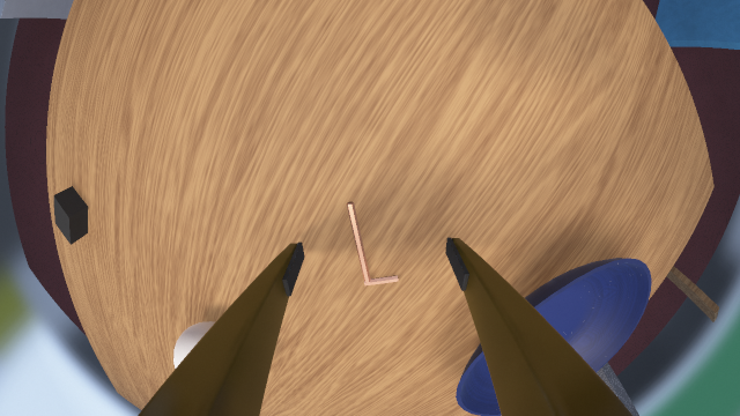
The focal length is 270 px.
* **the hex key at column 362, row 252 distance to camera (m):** 0.128
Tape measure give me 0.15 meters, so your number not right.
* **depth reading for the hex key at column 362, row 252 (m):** 0.15
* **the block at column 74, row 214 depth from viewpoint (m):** 0.132
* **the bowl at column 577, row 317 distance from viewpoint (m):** 0.175
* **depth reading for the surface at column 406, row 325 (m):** 0.178
